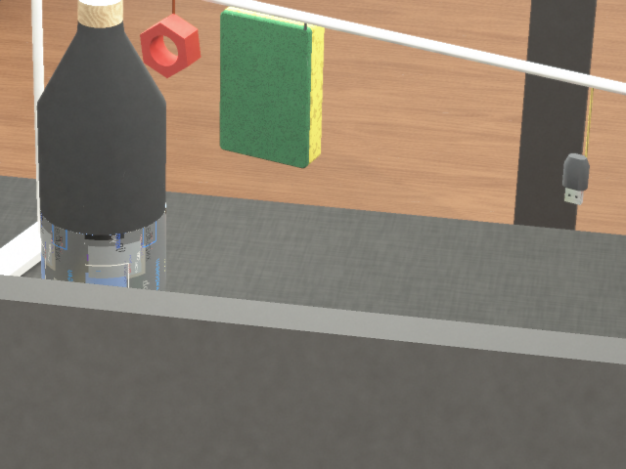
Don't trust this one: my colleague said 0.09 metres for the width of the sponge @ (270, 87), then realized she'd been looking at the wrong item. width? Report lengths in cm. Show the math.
Distance from the camera ~ 173.3 cm
Endpoints: (220, 86), (322, 89)
Size in pixels = sqrt((322 - 220)**2 + (89 - 86)**2) = 102 px
Focal length ~ 2340 px
Actual size = distance from the camera * size in pixels / focal length = 173.3 * 102 / 2340 = 7.6 cm
